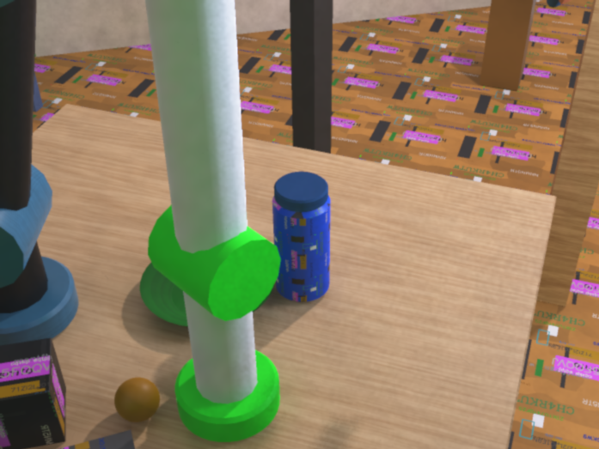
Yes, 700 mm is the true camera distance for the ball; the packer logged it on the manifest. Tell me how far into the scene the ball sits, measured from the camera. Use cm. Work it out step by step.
Depth = 70.0 cm (given)
No estimate is needed, so the answer is 70.0 cm.
